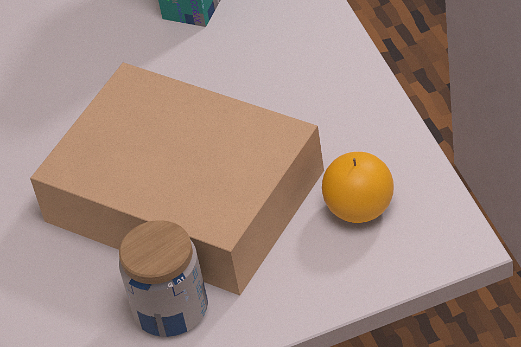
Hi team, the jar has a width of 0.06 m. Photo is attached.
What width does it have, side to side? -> 0.06 m wide.
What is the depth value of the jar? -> The depth is 1.32 m.
